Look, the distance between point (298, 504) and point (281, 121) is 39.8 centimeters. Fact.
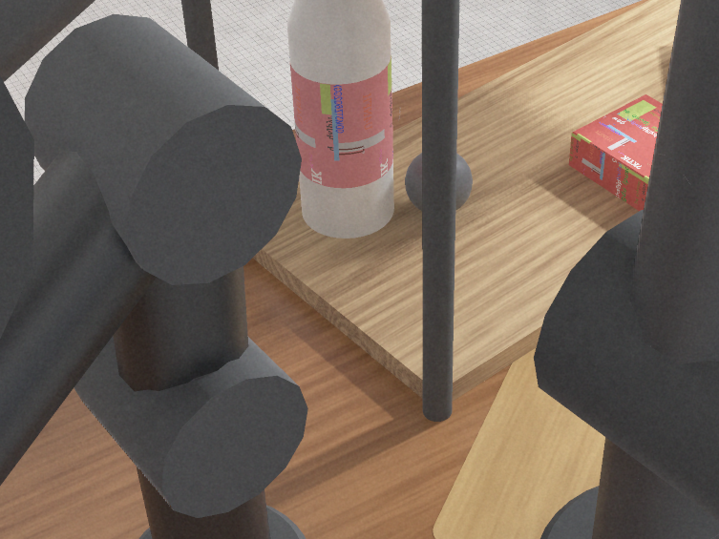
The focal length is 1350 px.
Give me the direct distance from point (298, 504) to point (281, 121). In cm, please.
The answer is 39.8 centimeters.
